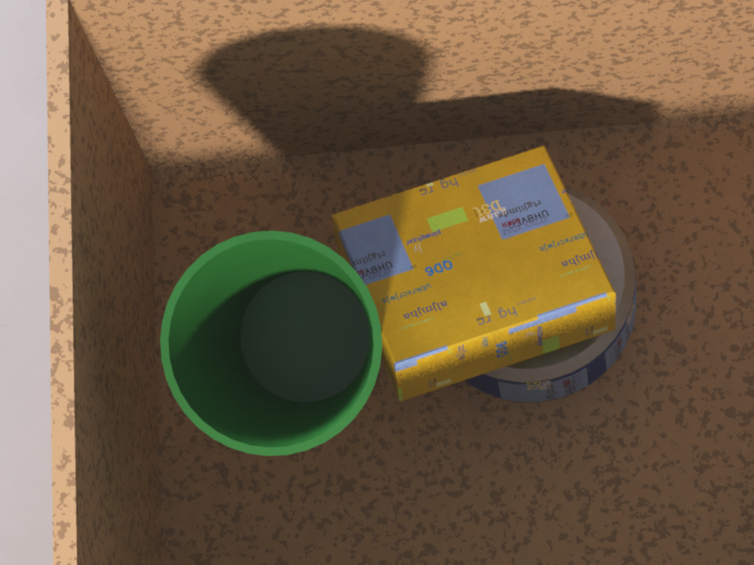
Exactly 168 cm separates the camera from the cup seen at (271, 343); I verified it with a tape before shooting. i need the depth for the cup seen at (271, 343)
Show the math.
Distance = 168.0 cm, as given
There's nothing to calculate: the depth is 168.0 cm.
